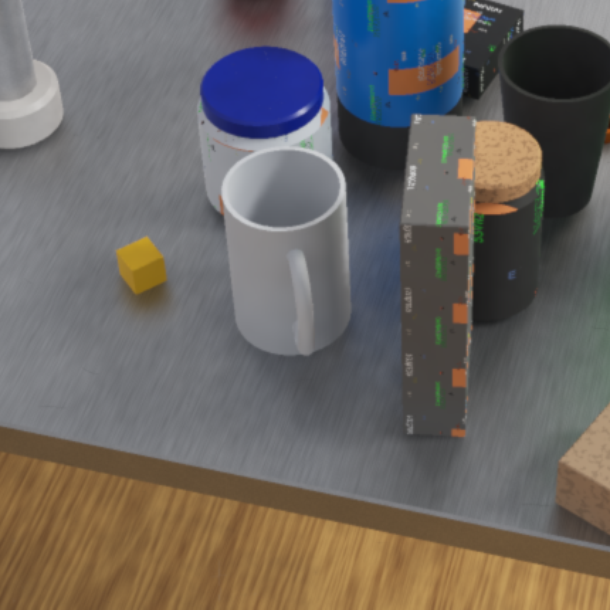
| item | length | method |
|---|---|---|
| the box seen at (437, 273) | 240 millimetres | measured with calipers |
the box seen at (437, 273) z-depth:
1180 millimetres
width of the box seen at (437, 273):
47 millimetres
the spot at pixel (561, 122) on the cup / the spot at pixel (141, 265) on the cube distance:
349 millimetres
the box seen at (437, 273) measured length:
240 millimetres
